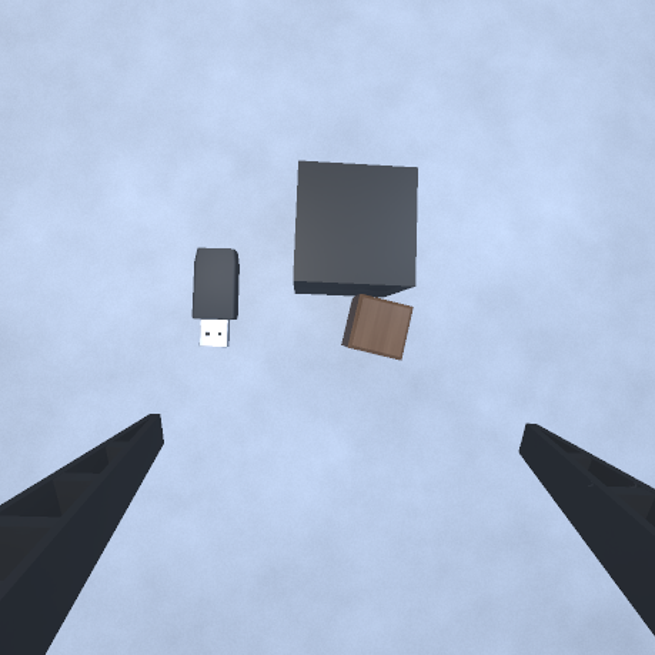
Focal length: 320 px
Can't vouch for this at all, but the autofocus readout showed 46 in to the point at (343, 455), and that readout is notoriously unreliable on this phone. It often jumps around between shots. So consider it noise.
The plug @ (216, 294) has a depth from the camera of 5 in.
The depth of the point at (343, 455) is 6 in.
